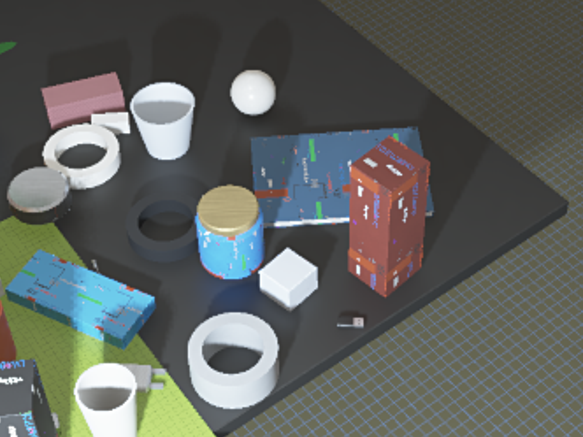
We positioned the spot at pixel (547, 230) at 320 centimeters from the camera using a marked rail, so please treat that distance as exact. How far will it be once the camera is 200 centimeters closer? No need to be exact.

120 centimeters

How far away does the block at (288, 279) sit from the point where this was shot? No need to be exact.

194 centimeters

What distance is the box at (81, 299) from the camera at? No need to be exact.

195 centimeters

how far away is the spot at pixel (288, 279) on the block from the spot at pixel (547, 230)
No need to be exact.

143 centimeters

